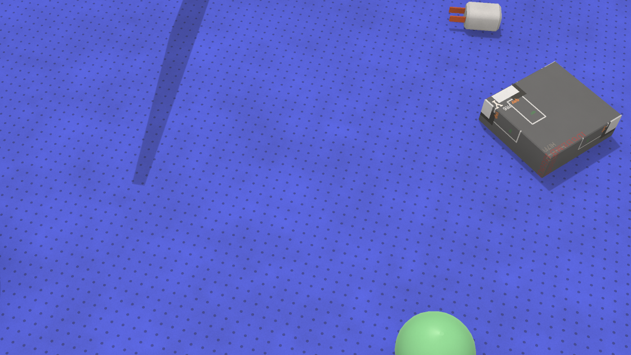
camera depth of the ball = 51.8 cm
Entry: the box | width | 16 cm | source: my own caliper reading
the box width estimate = 16 cm
